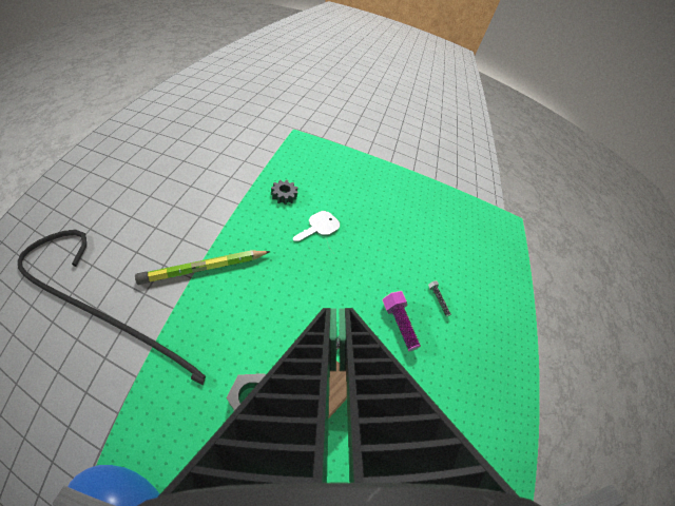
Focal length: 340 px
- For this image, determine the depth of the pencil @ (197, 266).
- Approximately 0.266 metres.
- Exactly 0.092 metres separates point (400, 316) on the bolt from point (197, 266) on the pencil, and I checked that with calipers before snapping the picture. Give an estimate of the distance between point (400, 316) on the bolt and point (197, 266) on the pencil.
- 0.092 metres.
